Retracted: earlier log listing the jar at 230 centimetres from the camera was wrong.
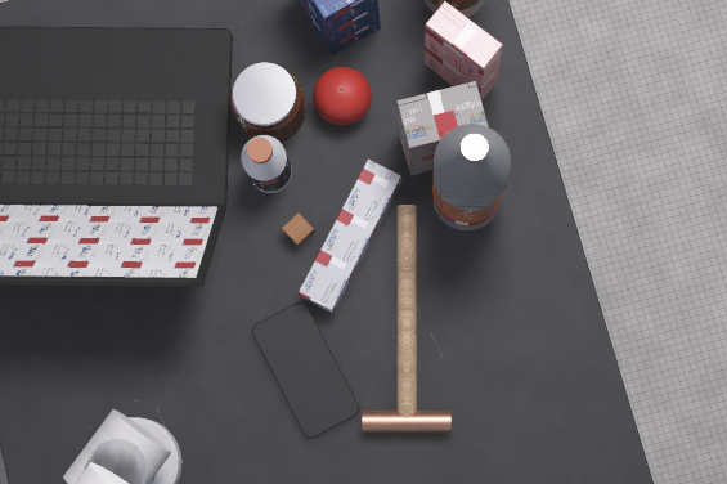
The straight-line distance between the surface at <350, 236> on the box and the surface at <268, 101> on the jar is 20 centimetres.
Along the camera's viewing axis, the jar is 190 centimetres out.
